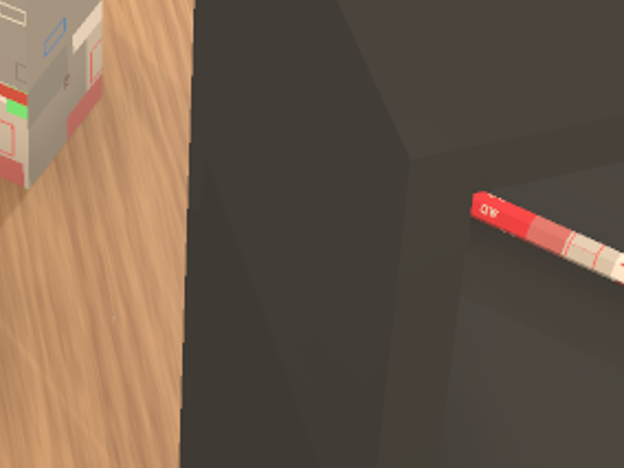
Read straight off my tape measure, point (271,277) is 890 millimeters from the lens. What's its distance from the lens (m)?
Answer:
0.89 m
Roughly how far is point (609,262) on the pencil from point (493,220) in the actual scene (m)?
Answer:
0.035 m
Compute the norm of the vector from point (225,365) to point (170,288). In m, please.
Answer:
0.316 m
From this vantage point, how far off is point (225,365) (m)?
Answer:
0.972 m
